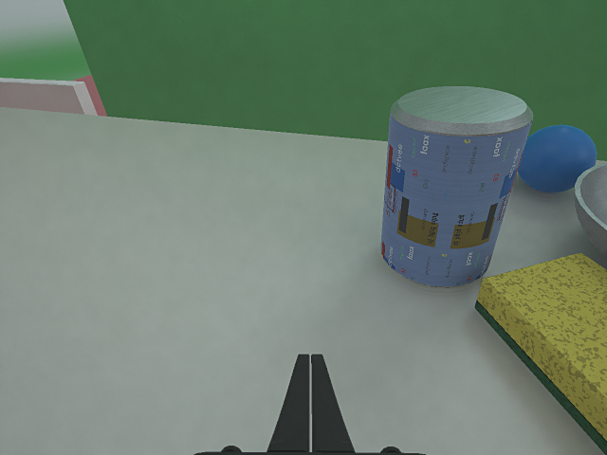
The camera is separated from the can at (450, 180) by 19.1 cm.
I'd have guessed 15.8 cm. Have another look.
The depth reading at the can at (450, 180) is 19.1 cm.
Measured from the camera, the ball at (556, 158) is 28.9 cm away.
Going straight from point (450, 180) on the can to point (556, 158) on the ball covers 16 cm.
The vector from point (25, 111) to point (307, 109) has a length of 54.2 cm.
